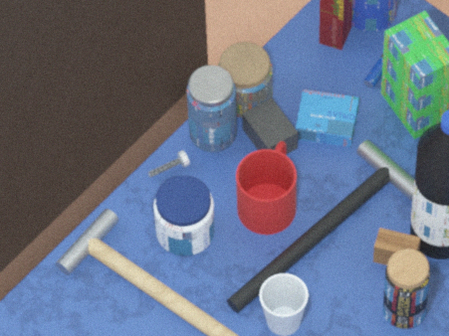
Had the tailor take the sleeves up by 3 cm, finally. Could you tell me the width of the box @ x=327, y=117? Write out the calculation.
Depth: about 375.0 cm
Endpoints: (297, 114), (354, 122)
Size in pixels = sqrt((354 - 297)^2 + (122 - 114)^2) = 58 px
Focal length: about 2580 px
Physical size = depth * size in pixels / focal length = 375.0 * 58 / 2580 = 8.4 cm
